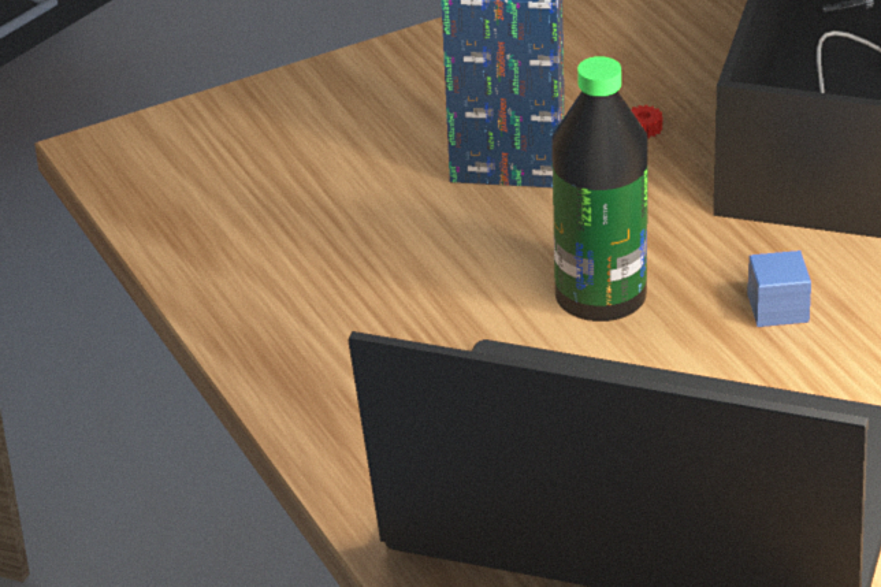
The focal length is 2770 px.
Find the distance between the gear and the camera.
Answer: Around 2.21m.
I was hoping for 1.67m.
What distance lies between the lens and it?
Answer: Around 2.21m.
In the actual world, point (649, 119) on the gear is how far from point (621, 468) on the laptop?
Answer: Just about 0.56m.
